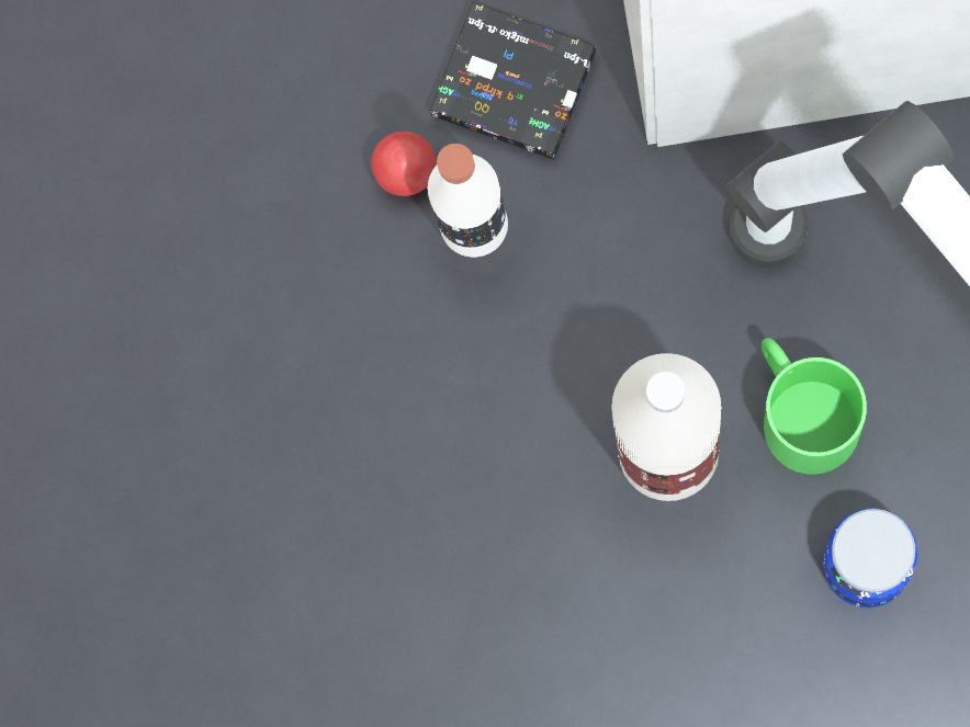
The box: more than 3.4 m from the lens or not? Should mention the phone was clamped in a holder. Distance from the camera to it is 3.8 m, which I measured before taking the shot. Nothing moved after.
Yes
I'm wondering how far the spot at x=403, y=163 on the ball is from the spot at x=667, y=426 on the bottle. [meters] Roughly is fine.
0.5 m
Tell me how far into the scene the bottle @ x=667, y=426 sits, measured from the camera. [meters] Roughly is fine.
3.4 m
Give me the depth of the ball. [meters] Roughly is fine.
3.7 m
